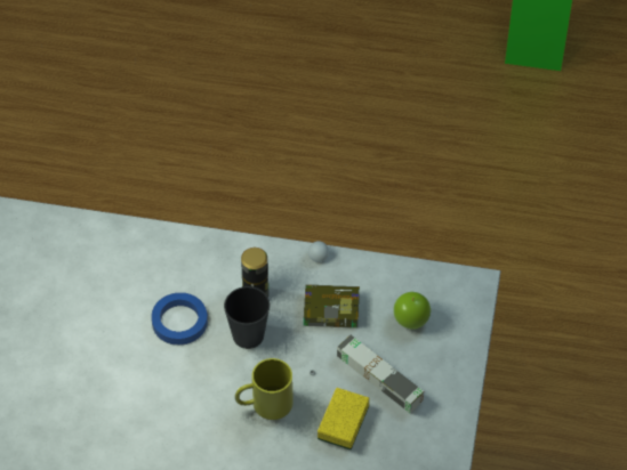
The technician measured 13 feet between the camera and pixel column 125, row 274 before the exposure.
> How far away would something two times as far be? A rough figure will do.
That would be 26 feet.
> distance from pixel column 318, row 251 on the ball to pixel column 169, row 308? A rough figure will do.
Straight line: 1 foot.
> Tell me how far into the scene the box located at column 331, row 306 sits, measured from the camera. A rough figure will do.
The depth is 13 feet.
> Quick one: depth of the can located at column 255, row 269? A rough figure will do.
The camera is 13 feet from the can located at column 255, row 269.
